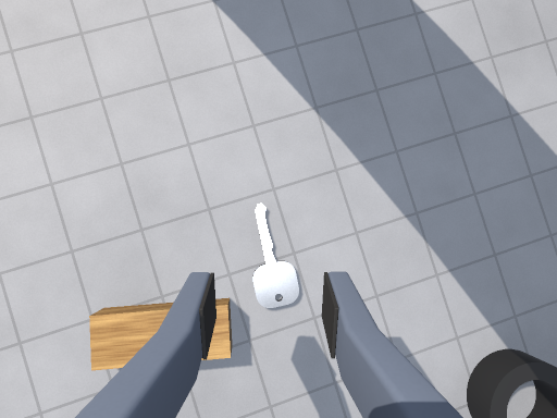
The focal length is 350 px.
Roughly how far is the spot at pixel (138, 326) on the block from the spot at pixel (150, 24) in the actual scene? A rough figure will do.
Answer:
~15 cm
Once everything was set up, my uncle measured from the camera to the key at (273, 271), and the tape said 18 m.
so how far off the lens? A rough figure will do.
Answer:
It looks closer to 18 cm, so I'd double-check that 18 m.
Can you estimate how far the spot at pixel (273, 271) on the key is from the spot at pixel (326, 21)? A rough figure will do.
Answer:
~14 cm
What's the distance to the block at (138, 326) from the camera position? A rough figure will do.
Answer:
~16 cm
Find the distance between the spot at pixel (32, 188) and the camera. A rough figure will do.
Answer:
~18 cm
